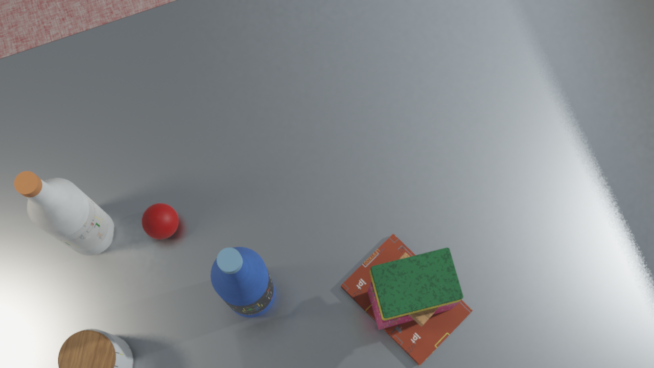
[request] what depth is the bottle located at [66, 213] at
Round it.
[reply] The camera is 116 centimeters from the bottle located at [66, 213].
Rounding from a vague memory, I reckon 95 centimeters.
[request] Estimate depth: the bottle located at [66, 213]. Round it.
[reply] The bottle located at [66, 213] sits about 116 centimeters away.
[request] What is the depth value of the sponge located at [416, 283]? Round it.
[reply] Close to 116 centimeters.
